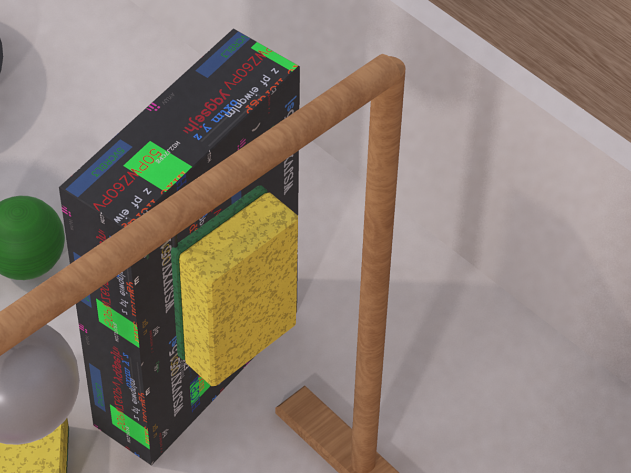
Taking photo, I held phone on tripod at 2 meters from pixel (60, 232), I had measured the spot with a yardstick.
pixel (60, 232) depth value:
2 meters.
